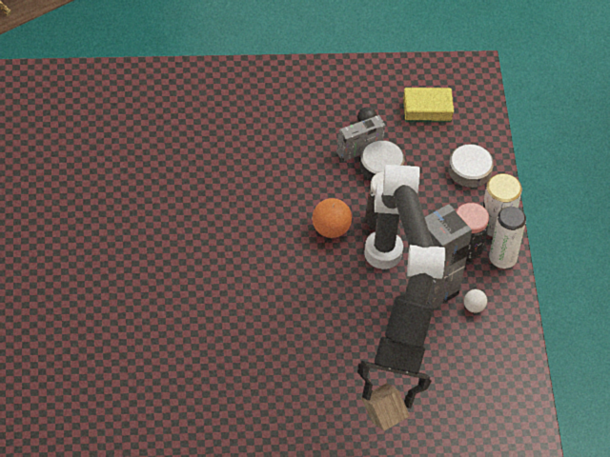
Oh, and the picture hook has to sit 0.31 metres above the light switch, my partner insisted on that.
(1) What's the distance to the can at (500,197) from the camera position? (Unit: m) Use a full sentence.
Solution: The range from the camera to the can at (500,197) is 4.38 metres.
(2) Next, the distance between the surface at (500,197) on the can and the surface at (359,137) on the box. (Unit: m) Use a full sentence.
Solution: The straight-line distance between the surface at (500,197) on the can and the surface at (359,137) on the box is 0.32 metres.
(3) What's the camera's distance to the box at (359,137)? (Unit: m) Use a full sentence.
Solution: In camera coordinates, the box at (359,137) has a depth of 4.52 metres.
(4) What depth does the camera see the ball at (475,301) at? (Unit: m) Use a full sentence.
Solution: Seen from the camera, the ball at (475,301) lies at a depth of 4.34 metres.
